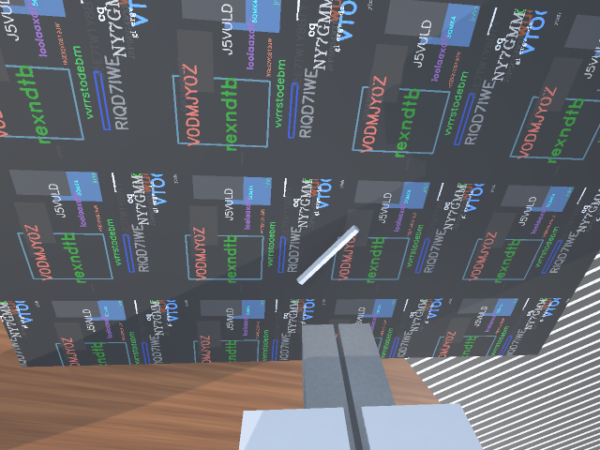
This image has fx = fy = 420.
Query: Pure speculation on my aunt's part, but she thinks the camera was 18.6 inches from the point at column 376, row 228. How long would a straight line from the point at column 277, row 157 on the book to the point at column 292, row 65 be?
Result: It comes to 1.2 inches.
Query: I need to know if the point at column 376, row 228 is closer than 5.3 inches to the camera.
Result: Nope.
